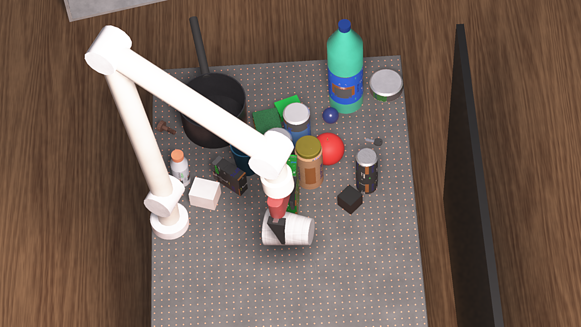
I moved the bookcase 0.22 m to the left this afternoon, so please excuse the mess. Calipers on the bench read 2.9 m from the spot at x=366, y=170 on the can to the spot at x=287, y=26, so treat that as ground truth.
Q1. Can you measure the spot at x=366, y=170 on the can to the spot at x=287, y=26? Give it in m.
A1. 2.9

